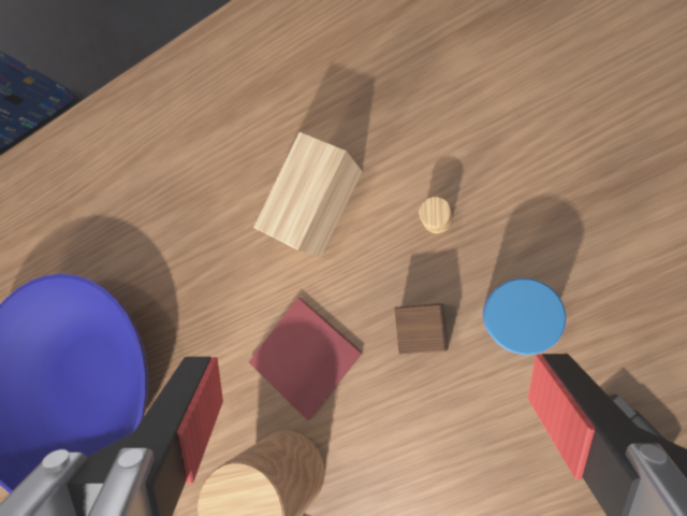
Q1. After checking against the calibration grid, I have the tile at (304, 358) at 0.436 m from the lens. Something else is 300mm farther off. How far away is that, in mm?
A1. That comes to 736mm.

